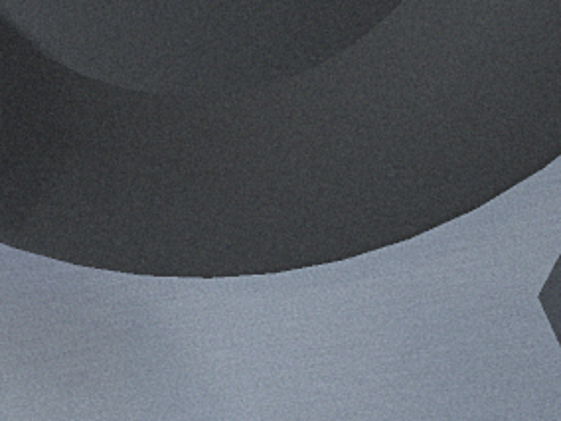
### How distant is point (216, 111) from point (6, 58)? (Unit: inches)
Roughly 1.9 inches.

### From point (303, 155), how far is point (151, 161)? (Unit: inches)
Roughly 1.4 inches.

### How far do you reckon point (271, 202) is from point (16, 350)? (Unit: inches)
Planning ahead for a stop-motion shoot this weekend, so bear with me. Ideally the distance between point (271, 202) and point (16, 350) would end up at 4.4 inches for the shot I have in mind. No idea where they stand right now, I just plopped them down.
The distance is about 4.6 inches.

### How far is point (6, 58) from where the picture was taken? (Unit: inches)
6 inches or so.

